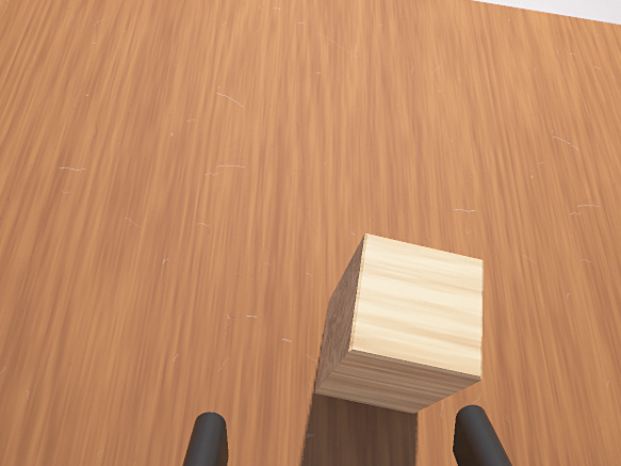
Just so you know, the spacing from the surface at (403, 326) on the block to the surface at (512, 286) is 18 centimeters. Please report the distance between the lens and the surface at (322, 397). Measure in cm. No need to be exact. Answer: 34 centimeters
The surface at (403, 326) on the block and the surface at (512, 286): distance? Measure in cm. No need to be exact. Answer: 18 centimeters
